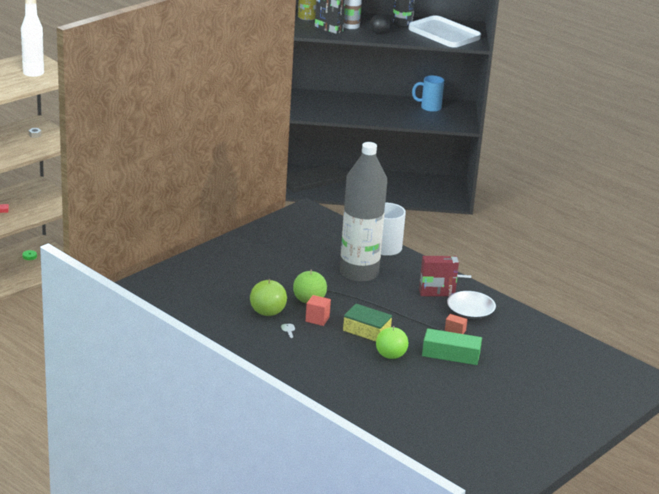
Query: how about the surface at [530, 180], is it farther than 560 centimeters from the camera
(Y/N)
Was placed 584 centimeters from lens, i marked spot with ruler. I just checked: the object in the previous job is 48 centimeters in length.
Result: Y.
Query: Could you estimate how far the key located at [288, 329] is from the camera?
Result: 332 centimeters.
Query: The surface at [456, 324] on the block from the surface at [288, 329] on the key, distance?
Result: 38 centimeters.
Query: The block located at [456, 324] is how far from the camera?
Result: 334 centimeters.
